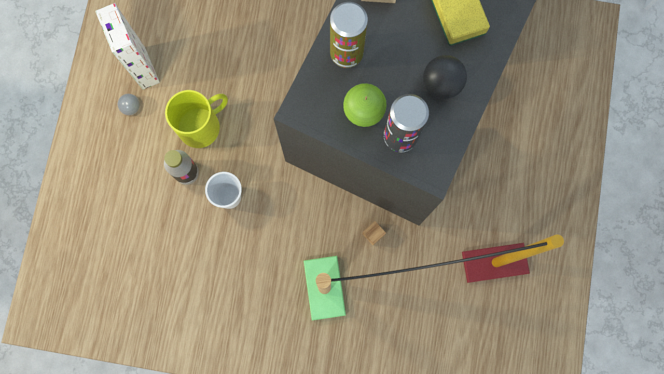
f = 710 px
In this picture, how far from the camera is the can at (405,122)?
Approx. 97.8 centimetres

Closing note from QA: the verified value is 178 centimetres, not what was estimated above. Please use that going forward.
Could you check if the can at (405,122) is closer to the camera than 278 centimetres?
Yep

